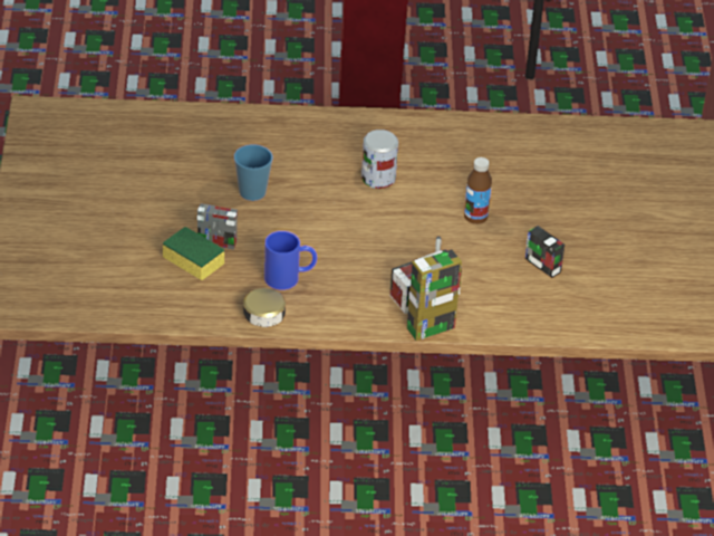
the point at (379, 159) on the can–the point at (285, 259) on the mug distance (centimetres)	38
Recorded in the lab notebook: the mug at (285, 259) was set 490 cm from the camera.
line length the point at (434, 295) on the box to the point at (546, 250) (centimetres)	32
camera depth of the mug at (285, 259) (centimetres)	490
